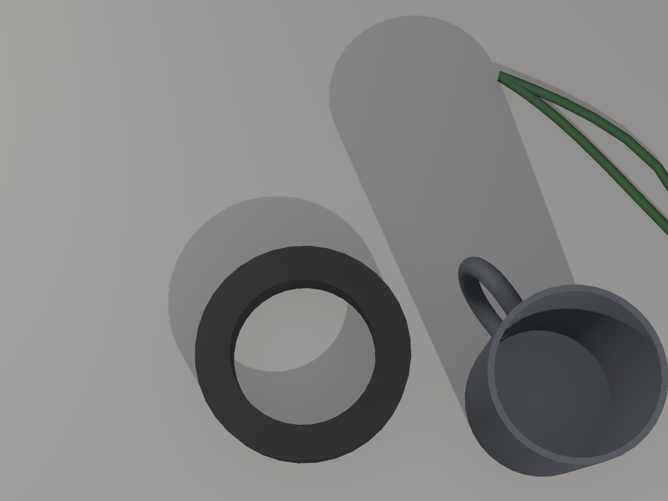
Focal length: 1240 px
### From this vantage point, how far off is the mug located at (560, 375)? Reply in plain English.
Looks like 0.661 m.

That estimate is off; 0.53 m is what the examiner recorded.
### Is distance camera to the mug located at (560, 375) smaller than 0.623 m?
yes

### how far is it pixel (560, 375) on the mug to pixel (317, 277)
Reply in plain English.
I get 0.112 m.

